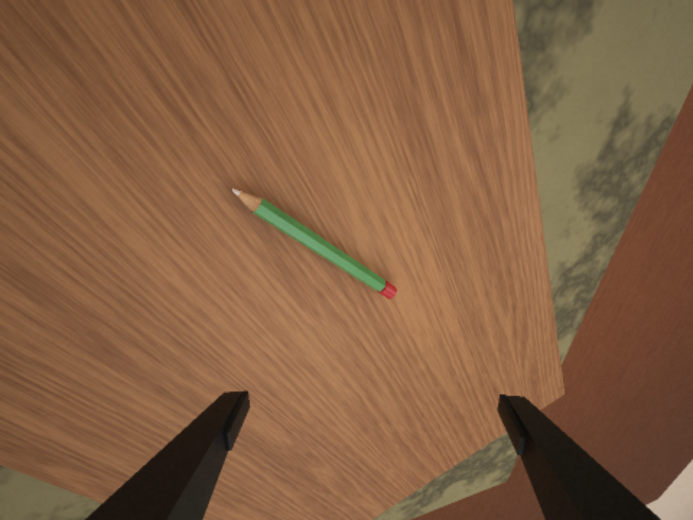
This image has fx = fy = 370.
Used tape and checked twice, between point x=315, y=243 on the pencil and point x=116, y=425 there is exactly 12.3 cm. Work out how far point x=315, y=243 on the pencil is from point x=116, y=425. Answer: 12.3 cm.
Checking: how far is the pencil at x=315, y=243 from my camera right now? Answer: 15 cm.
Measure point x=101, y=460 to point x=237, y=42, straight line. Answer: 18.9 cm.
